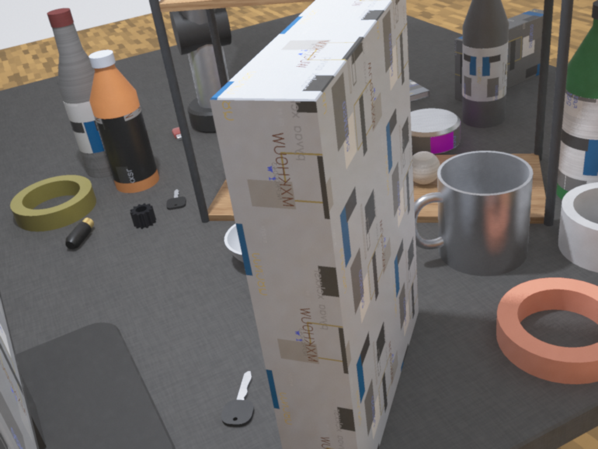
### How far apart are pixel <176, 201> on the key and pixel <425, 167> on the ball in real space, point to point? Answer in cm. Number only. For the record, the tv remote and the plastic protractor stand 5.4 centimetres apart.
32.1

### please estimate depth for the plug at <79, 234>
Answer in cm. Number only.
81.8

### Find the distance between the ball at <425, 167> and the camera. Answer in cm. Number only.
80.3

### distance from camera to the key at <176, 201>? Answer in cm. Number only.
88

